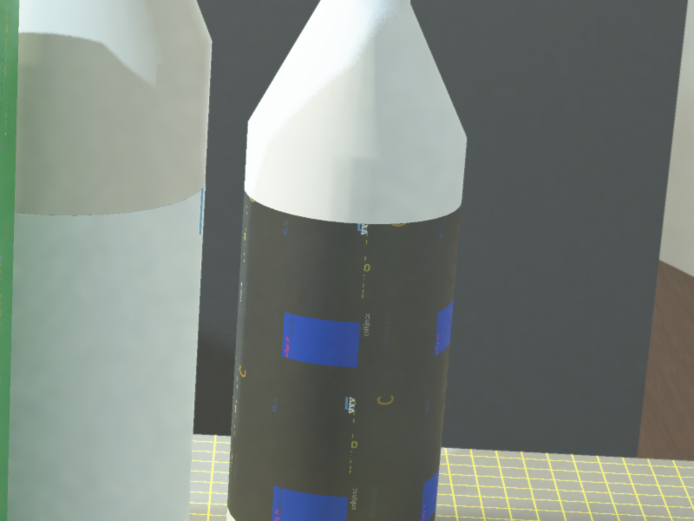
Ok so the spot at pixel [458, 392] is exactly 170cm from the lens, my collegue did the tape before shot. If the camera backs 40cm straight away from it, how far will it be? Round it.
210cm.
